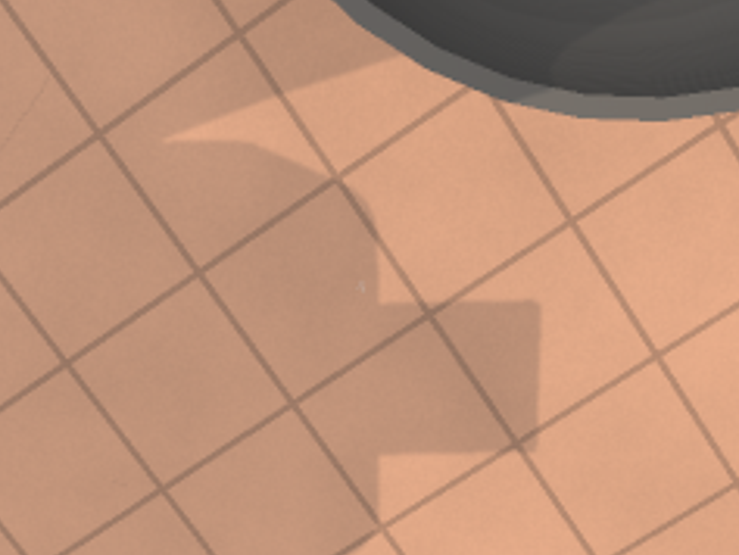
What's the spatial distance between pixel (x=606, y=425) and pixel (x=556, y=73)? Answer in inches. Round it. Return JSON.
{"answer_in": 3}

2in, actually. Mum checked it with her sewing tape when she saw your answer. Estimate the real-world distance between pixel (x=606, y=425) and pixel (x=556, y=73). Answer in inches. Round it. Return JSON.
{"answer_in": 2}

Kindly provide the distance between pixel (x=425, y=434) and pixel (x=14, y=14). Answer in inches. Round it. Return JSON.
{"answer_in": 3}

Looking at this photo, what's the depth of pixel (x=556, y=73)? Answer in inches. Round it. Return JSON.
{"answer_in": 4}

